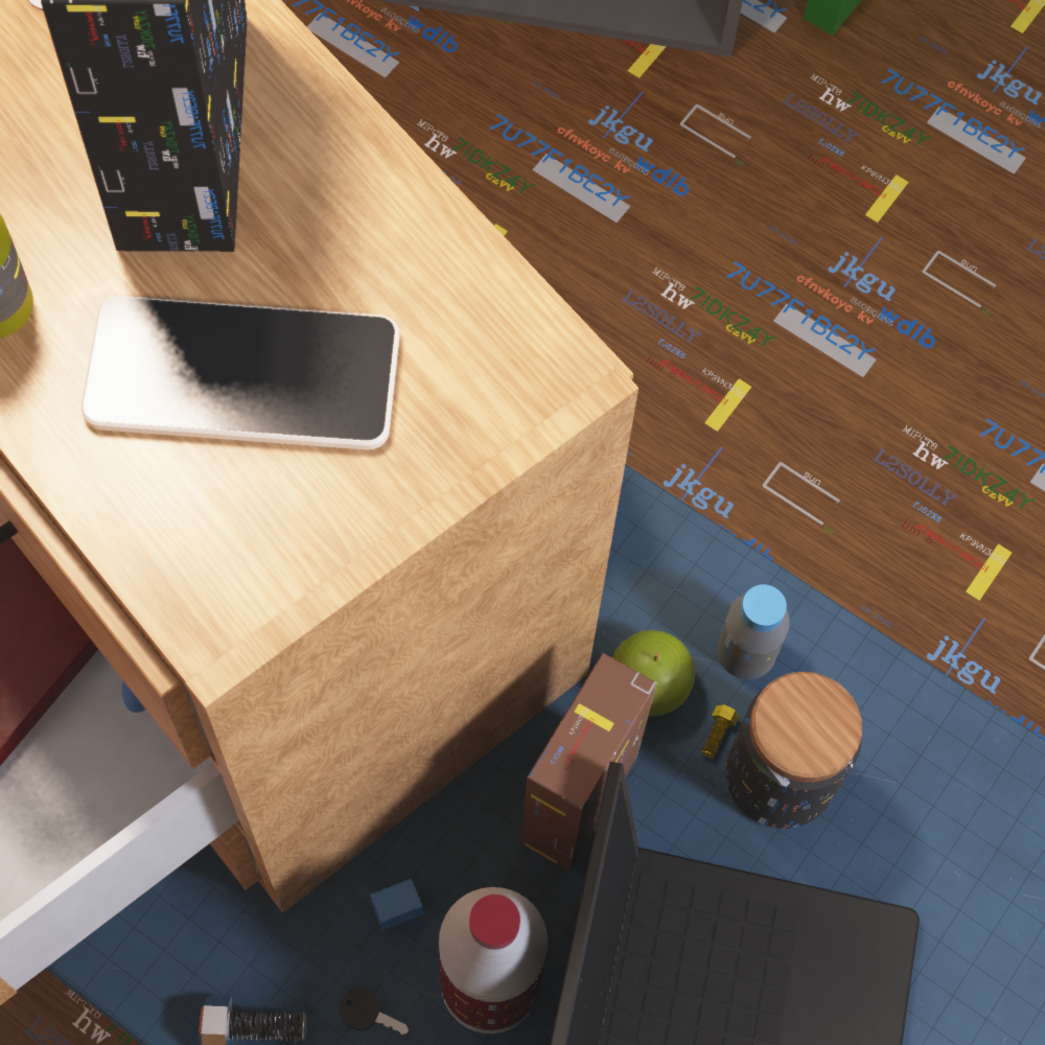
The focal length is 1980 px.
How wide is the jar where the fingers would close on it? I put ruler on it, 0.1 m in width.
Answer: 0.1 m
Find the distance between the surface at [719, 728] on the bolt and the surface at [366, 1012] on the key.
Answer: 0.42 m
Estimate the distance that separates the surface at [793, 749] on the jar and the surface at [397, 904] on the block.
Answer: 0.38 m
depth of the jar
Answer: 1.71 m
